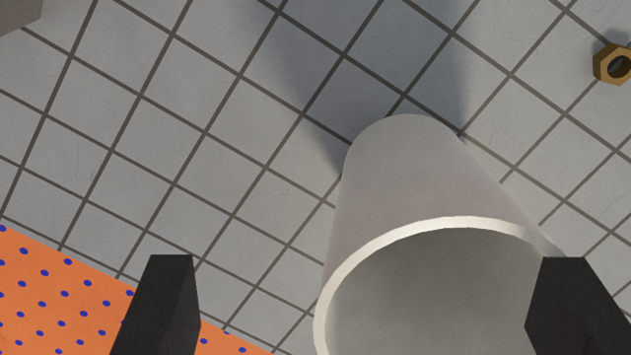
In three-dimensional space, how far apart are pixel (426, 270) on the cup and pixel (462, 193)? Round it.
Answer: approx. 7 cm
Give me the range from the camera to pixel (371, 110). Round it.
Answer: approx. 21 cm
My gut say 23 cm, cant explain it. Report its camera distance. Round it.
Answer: approx. 21 cm
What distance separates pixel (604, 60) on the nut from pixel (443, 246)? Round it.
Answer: approx. 9 cm
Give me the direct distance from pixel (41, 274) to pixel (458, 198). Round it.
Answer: approx. 20 cm
